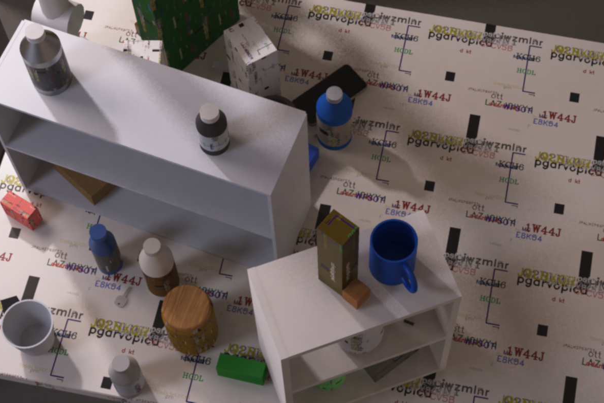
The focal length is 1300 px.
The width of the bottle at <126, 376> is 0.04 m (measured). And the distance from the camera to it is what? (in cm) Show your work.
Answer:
True size ~ 4.0 cm, as given
Edges: (112, 383), (140, 369)
Size in the image = sqrt((140 - 112)**2 + (383 - 369)**2) = 31 px
Depth = focal length * true size / size in the image = 1300 * 4.0 / 31 = 167.7 cm
